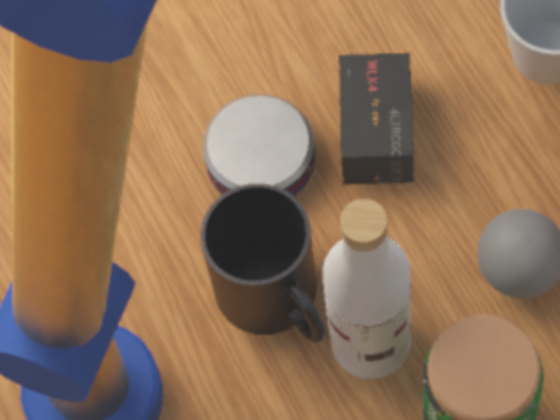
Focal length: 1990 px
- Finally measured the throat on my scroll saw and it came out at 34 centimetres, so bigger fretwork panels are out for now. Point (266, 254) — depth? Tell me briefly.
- About 151.7 centimetres.
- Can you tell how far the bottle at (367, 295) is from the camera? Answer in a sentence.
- It's 133.6 centimetres away.
